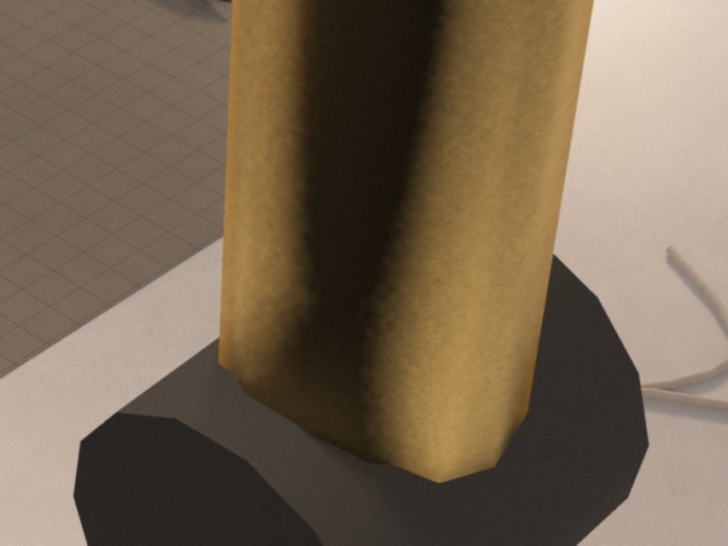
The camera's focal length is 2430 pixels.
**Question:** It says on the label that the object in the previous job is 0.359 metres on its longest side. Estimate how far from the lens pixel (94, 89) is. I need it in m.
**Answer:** 0.934 metres.

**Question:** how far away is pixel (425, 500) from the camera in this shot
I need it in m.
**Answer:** 0.522 metres.

